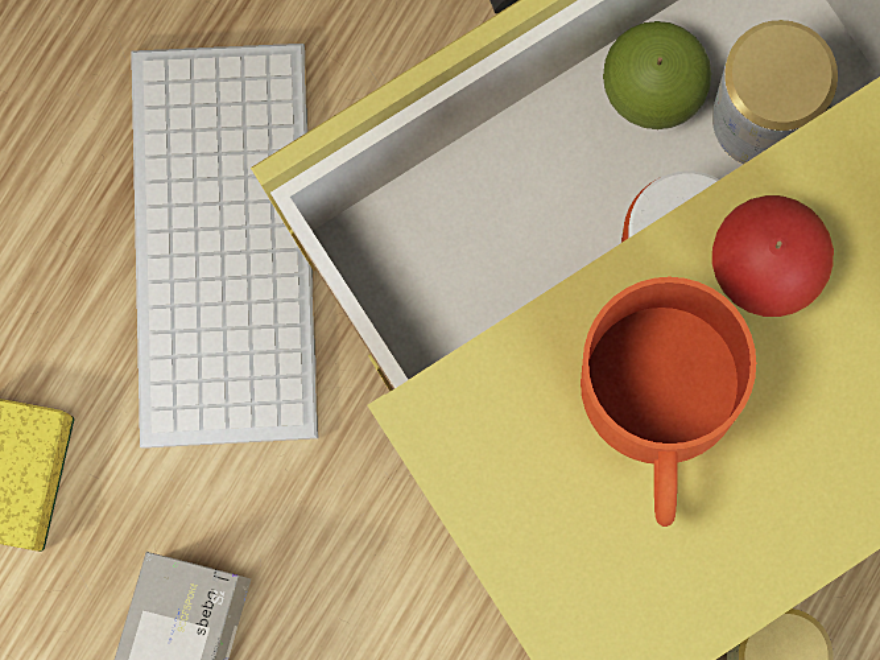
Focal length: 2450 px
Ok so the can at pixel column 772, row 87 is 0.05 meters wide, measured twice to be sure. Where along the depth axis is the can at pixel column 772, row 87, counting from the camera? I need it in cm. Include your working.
True span = 5.0 cm, as given
Edges: (737, 38), (796, 129)
Span in the image = √((796 - 737)² + (129 - 38)²) = 108 px
Distance from the camera = focal length · true span / span in the image = 2450 · 5.0 / 108 = 113.4 cm
